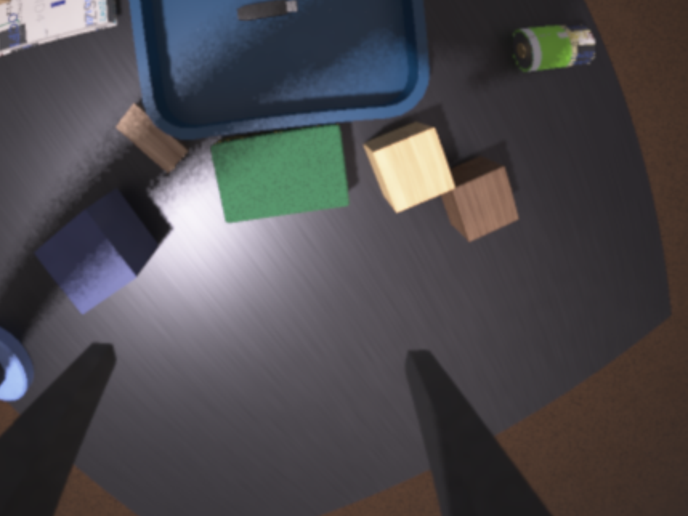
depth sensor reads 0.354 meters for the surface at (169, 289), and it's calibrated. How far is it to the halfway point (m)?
0.177 m.
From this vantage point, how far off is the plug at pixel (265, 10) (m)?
Approx. 0.272 m.
